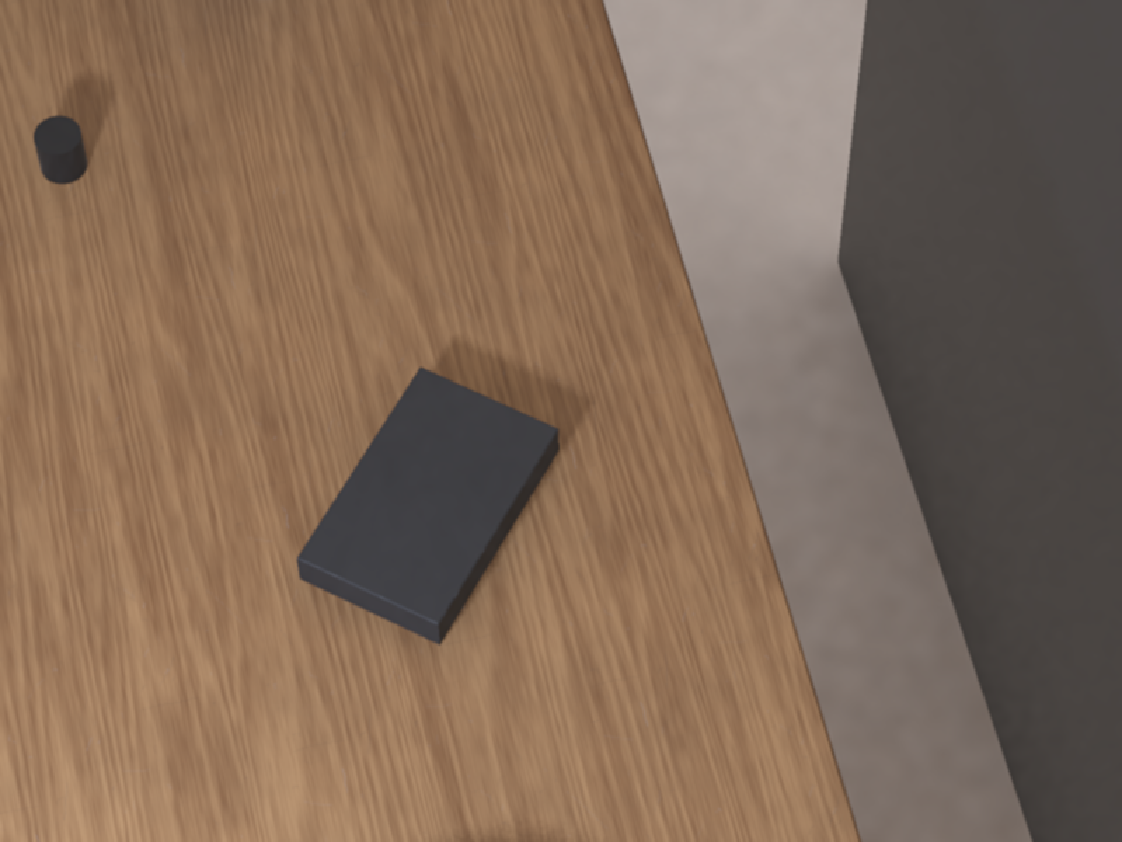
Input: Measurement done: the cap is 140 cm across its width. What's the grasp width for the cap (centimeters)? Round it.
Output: Roughly 3 cm. The 140 cm figure must have the wrong number or unit.
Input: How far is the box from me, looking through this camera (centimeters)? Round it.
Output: 189 cm.
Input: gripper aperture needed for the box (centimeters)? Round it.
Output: 9 cm.
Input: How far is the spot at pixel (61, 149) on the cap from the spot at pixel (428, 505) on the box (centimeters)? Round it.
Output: 33 cm.
